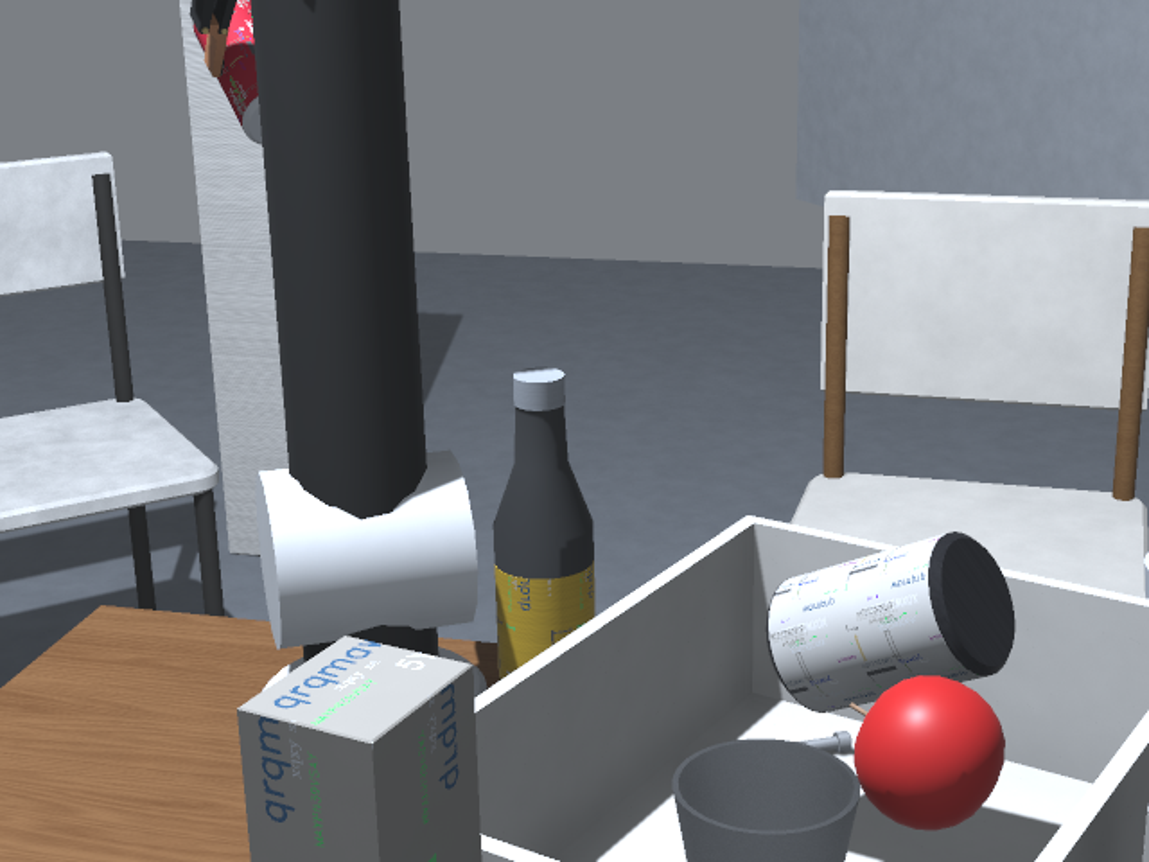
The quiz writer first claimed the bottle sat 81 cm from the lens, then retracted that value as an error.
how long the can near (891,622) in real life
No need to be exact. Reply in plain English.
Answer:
The true length of the can near (891,622), not its pixel size, is 13 cm.
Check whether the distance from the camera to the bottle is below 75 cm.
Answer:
No.
